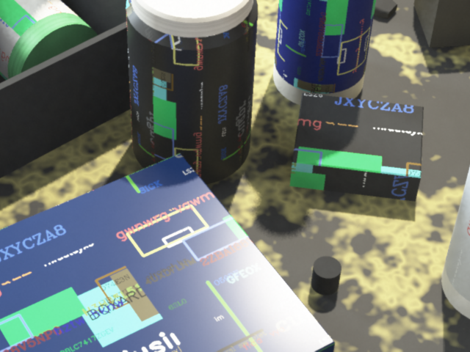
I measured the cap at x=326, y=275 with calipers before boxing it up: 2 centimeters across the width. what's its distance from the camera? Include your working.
Actual size = 2.0 cm (as stated)
Opposite edges: (312, 273), (339, 277)
Size in pixels = sqrt((339 - 312)^2 + (277 - 273)^2) = 27 px
Focal length: about 1170 px
Distance from the camera = focal length * actual size / size in pixels = 1170 * 2.0 / 27 = 86.7 cm
